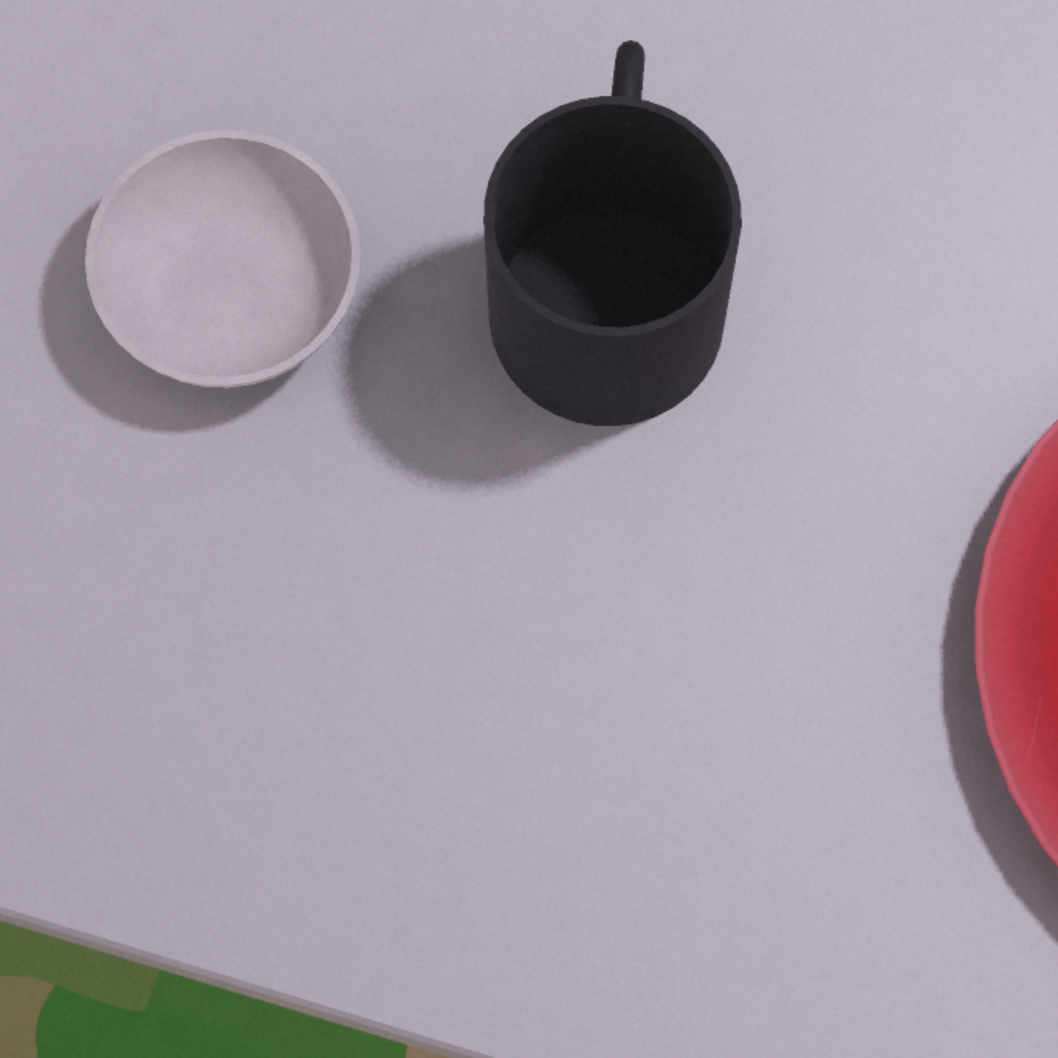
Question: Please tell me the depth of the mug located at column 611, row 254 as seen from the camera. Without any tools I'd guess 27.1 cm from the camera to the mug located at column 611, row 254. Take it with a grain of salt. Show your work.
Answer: True span ≈ 10.5 cm
Endpoints: (493, 342), (729, 164)
Apparent span = √((729 - 493)² + (342 - 164)²) = 296 px
Focal length ≈ 2760 px
Distance from the camera = focal length · true span / apparent span = 2760 · 10.5 / 296 = 97.9 cm
